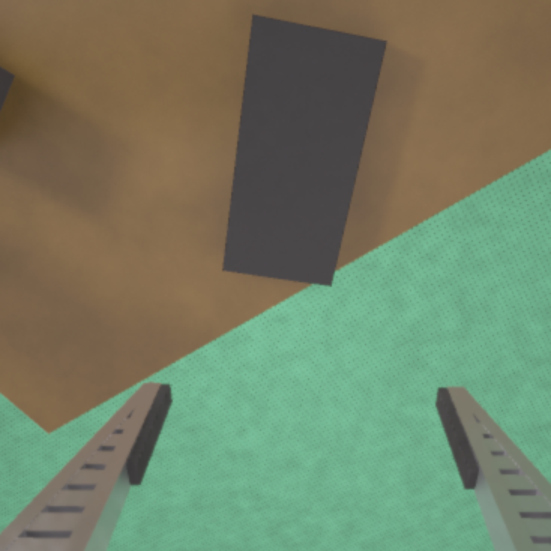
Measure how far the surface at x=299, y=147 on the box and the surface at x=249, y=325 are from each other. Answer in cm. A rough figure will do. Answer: about 113 centimetres
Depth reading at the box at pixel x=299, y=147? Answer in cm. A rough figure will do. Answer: about 31 centimetres
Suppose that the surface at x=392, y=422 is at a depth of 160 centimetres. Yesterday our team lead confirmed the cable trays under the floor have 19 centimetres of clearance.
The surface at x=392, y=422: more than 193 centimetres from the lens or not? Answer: no
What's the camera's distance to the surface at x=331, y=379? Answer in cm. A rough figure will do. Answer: about 152 centimetres
